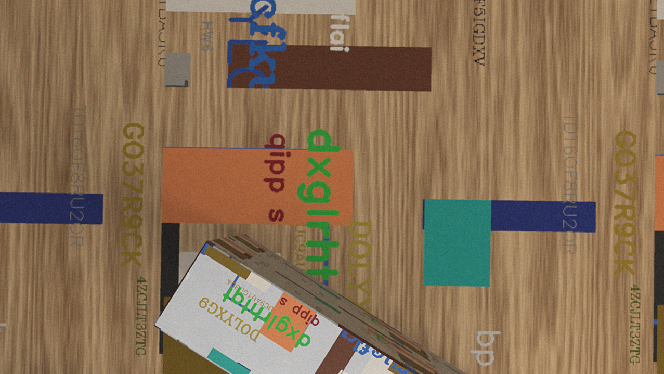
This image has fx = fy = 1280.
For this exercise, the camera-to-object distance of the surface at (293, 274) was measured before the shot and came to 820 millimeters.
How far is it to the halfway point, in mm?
410
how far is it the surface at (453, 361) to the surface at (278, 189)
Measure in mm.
176
